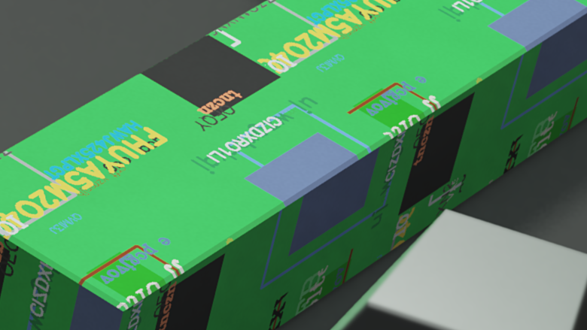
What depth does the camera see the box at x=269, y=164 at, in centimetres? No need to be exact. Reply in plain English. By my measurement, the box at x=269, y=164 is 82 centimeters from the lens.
The depth is 82 centimeters.
